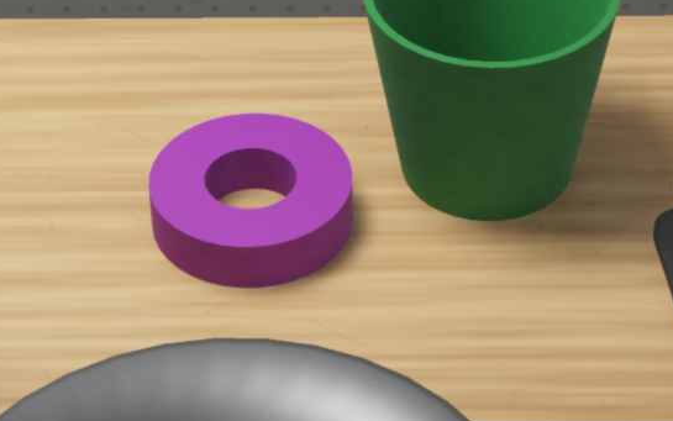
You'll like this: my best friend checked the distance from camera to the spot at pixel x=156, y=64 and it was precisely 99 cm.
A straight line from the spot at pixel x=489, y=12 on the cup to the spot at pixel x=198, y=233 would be 14 cm long.
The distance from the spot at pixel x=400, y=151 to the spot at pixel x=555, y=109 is 7 cm.
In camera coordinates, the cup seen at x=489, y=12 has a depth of 94 cm.
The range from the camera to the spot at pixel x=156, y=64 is 99 cm.
